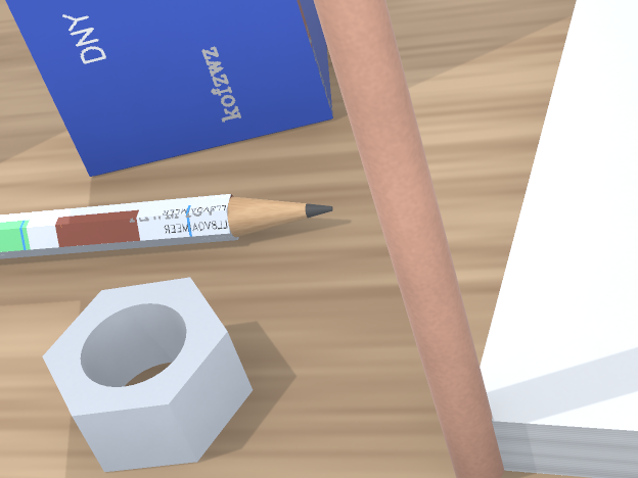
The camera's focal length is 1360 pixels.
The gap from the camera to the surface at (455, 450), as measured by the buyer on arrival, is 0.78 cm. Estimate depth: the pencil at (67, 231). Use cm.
Around 29.7 cm

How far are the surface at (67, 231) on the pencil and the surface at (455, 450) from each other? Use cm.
Around 11.2 cm

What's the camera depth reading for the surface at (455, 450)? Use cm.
About 22.4 cm, going by the photo. Is 0.78 cm a typo?

